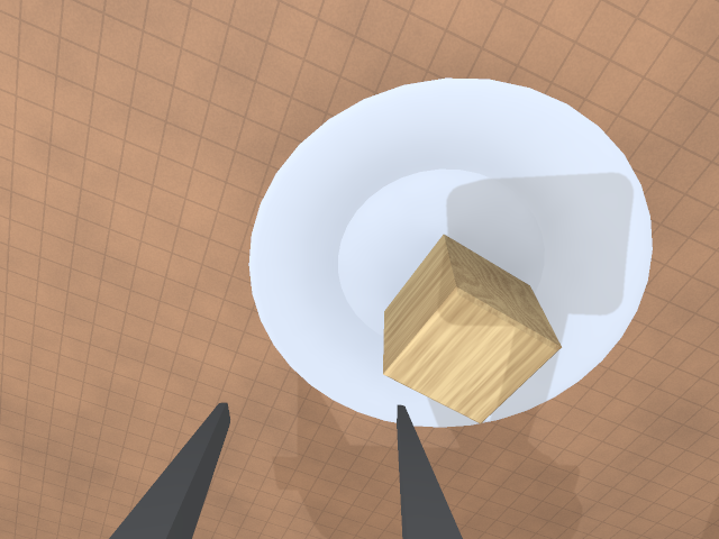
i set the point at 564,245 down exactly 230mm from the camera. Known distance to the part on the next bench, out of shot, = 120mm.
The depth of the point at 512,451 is 315mm.
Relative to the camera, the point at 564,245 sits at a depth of 230mm.
